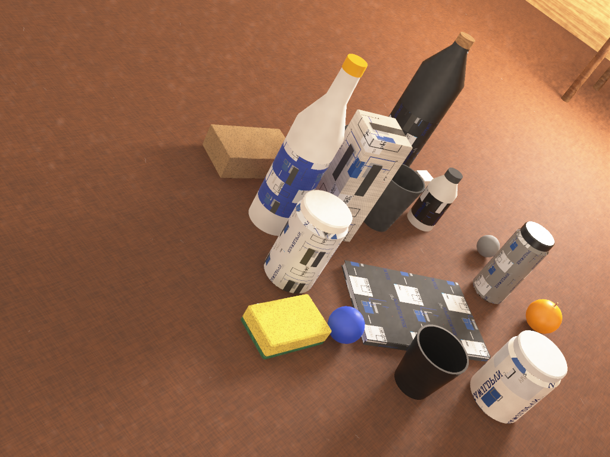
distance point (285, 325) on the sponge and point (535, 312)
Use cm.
49.7
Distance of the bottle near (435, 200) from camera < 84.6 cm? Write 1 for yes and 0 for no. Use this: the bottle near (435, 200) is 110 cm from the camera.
0
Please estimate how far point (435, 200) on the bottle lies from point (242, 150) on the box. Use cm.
34.2
